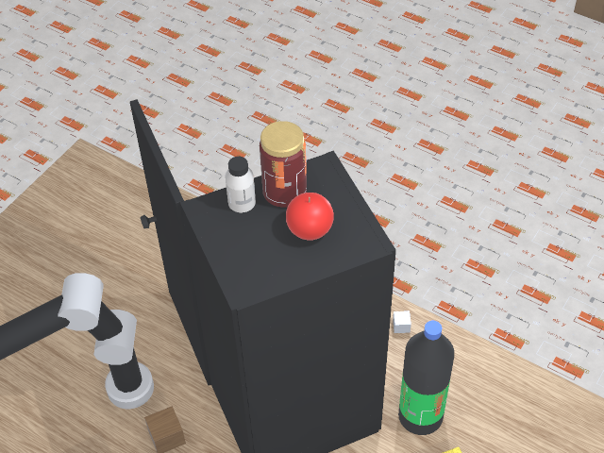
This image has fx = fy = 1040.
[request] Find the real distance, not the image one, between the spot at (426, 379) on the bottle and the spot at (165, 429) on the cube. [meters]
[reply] around 0.51 metres
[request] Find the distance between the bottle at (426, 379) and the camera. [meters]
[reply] around 1.85 metres
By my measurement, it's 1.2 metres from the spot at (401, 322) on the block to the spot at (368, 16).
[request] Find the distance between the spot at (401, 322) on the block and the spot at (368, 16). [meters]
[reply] 1.2 metres
